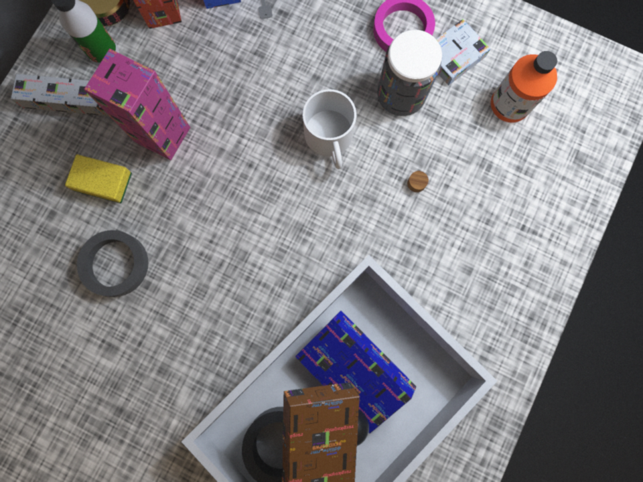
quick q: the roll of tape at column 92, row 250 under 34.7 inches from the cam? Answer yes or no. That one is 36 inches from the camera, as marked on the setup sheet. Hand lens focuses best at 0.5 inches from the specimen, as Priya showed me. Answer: no
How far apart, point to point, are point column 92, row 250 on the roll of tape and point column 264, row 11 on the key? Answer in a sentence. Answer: It comes to 21.5 inches.
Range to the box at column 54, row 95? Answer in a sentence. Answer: The depth is 37 inches.
